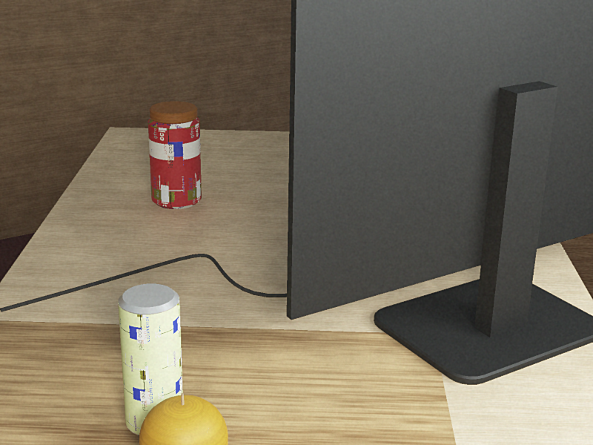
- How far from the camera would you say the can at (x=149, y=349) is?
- 81.1 cm
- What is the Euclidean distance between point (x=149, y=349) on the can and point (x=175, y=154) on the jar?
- 55 cm
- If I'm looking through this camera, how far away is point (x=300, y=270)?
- 87.1 cm
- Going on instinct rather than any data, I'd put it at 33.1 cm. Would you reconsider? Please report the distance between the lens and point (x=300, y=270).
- 87.1 cm
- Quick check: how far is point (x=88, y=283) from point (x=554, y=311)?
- 54.6 cm
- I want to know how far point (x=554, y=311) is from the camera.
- 106.8 cm
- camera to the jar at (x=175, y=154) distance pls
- 131.9 cm
